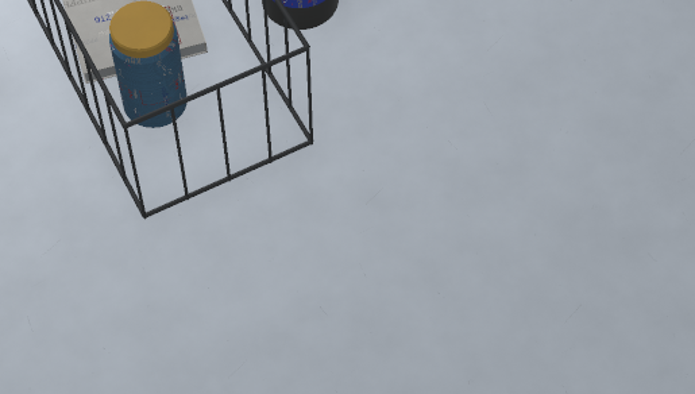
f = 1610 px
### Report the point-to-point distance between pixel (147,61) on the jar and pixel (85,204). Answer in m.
0.17 m.

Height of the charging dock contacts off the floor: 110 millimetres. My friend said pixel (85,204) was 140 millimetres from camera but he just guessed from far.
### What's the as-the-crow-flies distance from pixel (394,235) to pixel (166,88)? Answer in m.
0.28 m.

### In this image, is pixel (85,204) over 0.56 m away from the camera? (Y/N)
Y.

